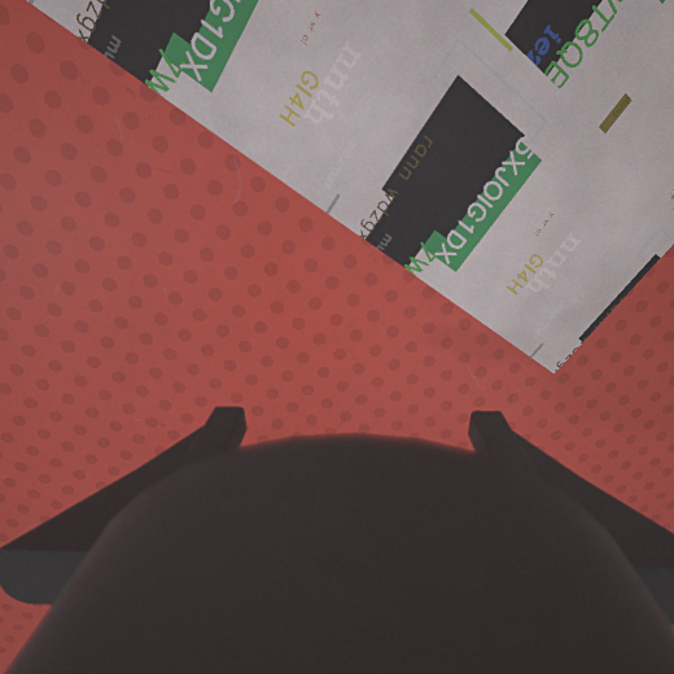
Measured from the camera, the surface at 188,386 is 18.2 cm away.
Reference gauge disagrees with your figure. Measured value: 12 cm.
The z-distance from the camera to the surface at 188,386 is 12 cm.
